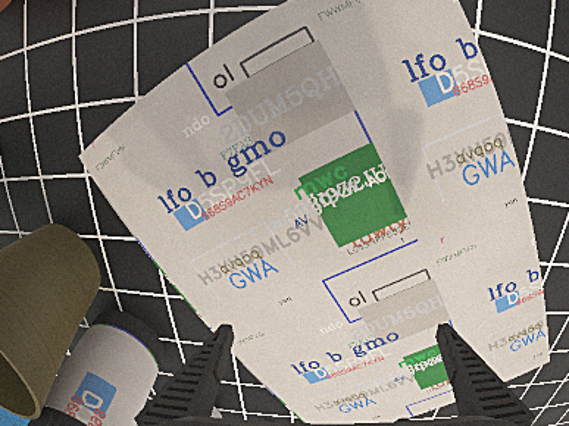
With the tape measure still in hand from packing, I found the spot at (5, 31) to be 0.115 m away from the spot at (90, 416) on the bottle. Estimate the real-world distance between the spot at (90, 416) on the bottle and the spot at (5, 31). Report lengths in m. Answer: 0.115 m
